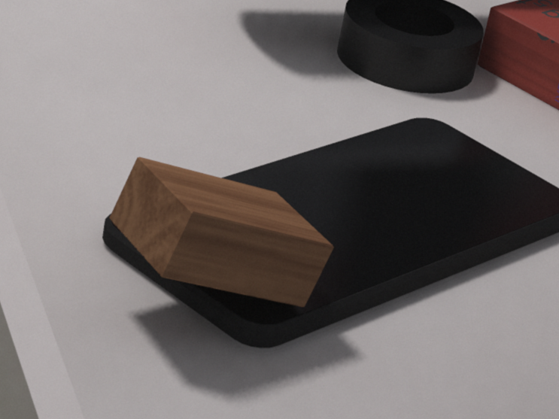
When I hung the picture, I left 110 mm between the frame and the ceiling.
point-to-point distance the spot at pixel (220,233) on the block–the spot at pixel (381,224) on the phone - 97 mm
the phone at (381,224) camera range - 618 mm
